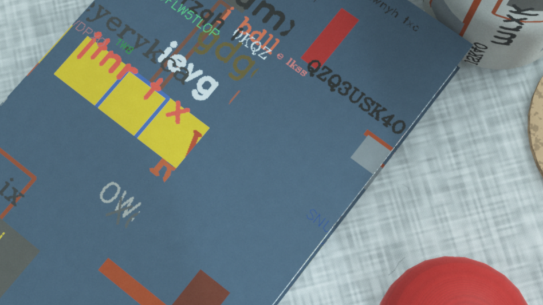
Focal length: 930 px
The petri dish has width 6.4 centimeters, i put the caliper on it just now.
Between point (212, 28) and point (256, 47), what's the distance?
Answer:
2.3 centimeters.
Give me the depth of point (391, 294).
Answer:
38.4 centimeters.
